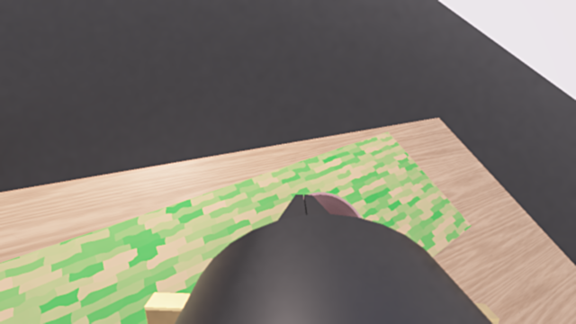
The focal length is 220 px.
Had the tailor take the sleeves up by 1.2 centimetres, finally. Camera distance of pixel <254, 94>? The camera is separated from pixel <254, 94> by 155.8 centimetres.
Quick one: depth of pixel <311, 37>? Pixel <311, 37> has a depth from the camera of 221.3 centimetres.
